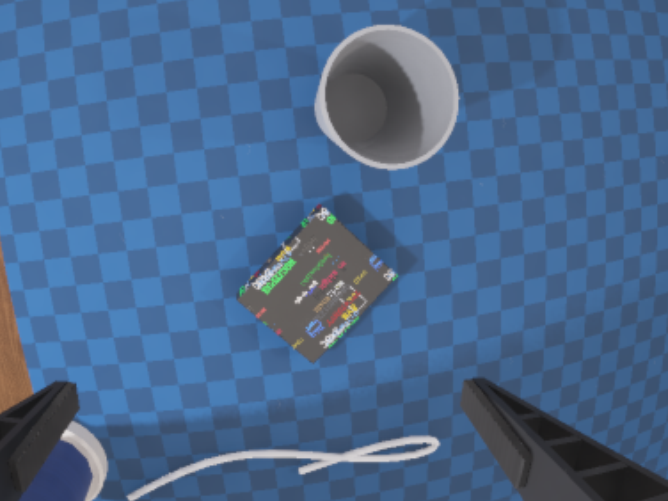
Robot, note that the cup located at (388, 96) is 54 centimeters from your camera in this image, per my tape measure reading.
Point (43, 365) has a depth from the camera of 54.4 centimeters.
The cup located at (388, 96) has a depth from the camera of 54 centimeters.
